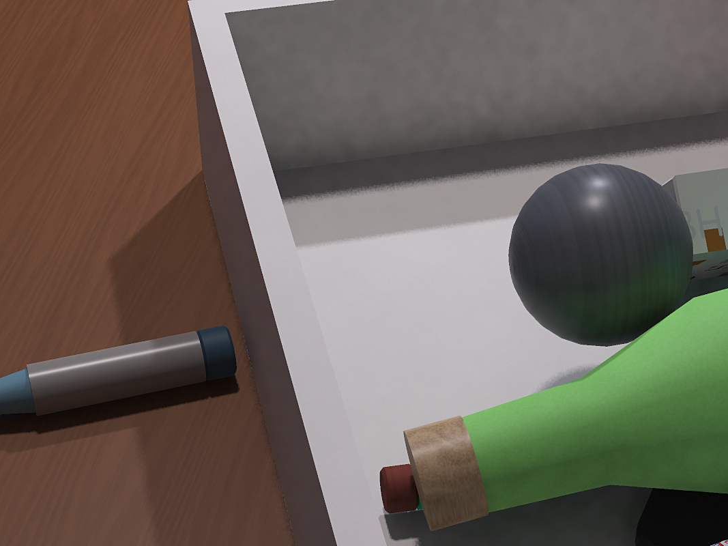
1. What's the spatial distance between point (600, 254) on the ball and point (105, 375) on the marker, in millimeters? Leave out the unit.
167
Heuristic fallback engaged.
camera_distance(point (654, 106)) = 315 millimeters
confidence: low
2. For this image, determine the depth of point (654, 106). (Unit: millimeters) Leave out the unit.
686
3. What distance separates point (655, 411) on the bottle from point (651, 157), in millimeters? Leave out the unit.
210
